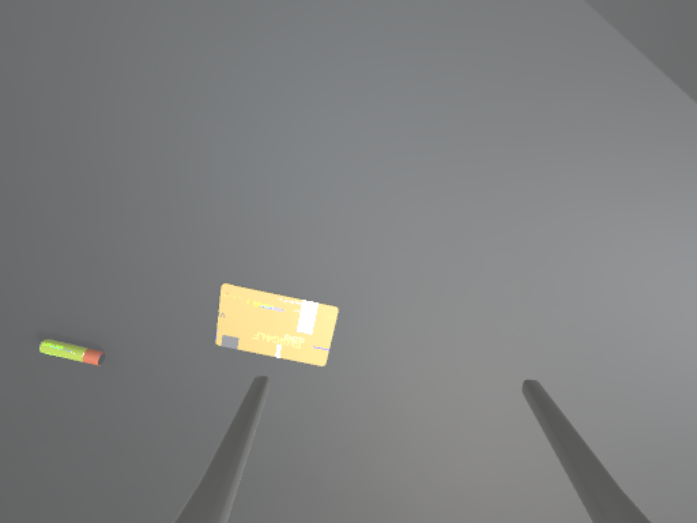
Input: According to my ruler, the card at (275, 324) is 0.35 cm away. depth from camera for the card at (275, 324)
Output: About 30.2 cm, going by the photo. Is 0.35 cm a typo?
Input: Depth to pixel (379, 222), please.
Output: Pixel (379, 222) sits about 26.9 cm away.
